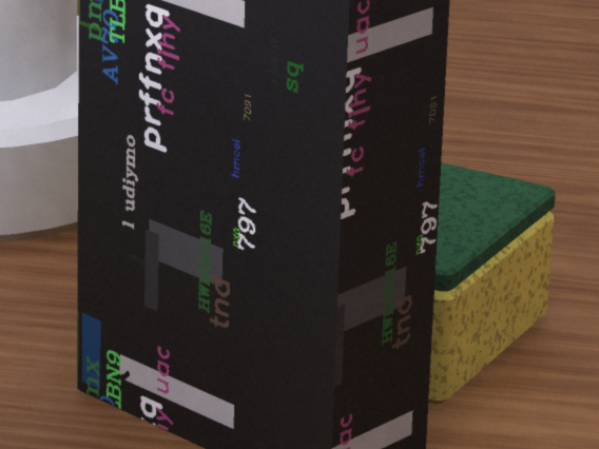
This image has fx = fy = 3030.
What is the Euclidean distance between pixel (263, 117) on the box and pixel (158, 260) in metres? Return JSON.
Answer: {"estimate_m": 0.058}
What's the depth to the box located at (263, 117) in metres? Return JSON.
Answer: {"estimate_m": 0.714}
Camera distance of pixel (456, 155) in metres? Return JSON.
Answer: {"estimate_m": 0.954}
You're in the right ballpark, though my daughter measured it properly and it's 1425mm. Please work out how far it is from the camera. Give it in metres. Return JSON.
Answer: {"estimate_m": 1.425}
